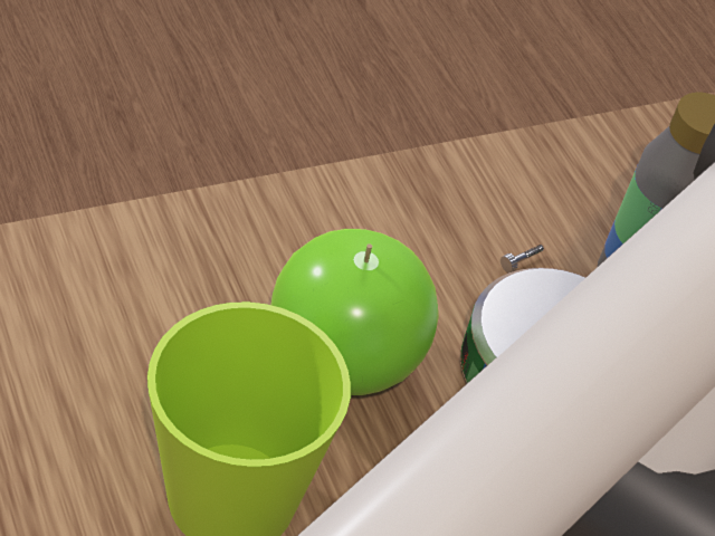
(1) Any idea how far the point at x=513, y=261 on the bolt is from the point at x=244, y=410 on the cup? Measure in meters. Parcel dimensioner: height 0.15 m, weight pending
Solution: About 0.185 m.
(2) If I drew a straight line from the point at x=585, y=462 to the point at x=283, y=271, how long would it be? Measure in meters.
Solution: About 0.323 m.
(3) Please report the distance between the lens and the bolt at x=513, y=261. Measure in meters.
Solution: About 0.754 m.
